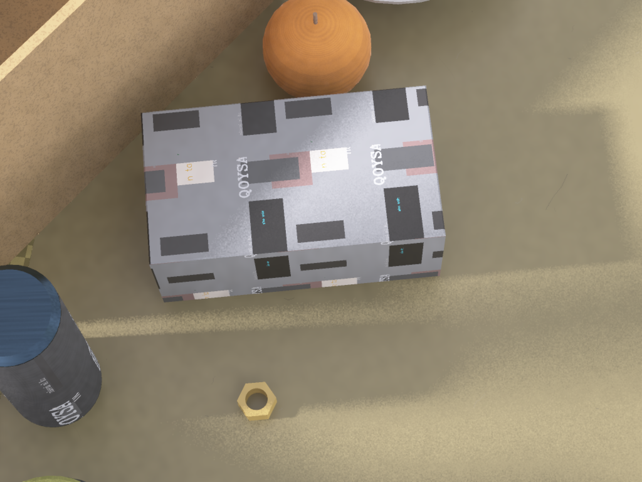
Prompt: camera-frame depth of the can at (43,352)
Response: 74 cm

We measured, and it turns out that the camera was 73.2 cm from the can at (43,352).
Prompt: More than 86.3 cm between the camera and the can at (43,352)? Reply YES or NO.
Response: NO

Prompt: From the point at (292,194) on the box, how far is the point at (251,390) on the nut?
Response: 11.4 cm

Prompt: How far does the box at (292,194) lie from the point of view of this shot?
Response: 82.2 cm

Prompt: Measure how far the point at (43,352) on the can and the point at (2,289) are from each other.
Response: 3.8 cm

